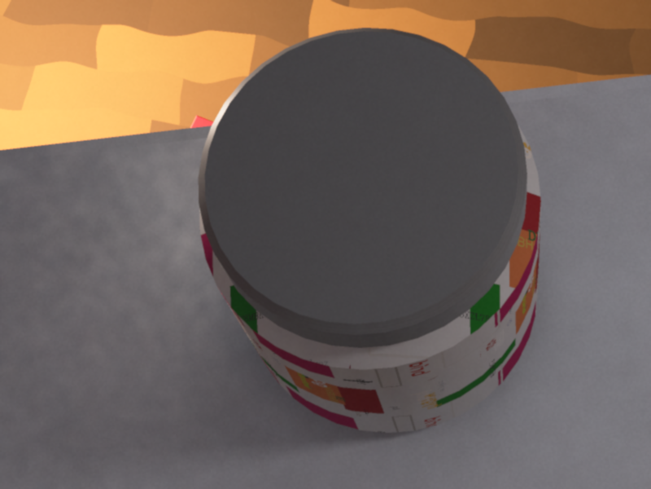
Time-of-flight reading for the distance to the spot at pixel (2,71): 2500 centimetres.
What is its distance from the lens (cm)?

I think there's been a mix-up: it looks like 100.8 centimetres, not 2500 centimetres.

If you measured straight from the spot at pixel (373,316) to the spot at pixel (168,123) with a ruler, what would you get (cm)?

65.7 centimetres.

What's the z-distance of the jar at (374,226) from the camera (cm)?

34.6 centimetres.

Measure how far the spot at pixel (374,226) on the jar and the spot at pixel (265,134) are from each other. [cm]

3.6 centimetres.

